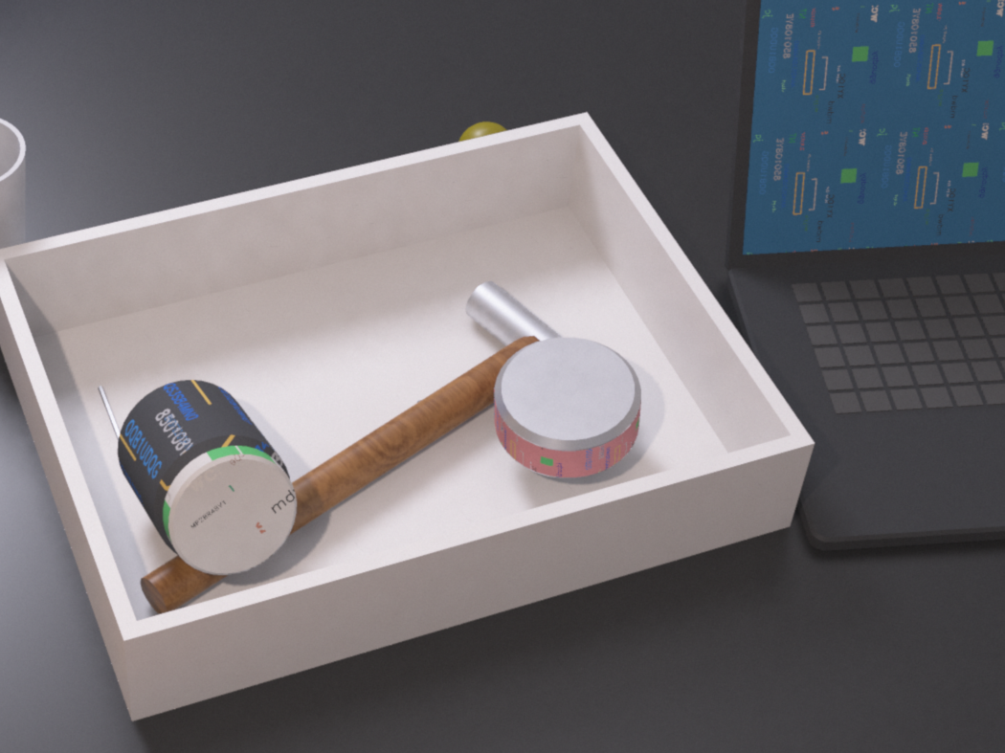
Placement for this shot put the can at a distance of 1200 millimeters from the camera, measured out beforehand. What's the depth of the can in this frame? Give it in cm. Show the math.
Depth = 120.0 cm (your figure)
There's nothing to calculate: the depth is 120.0 cm.
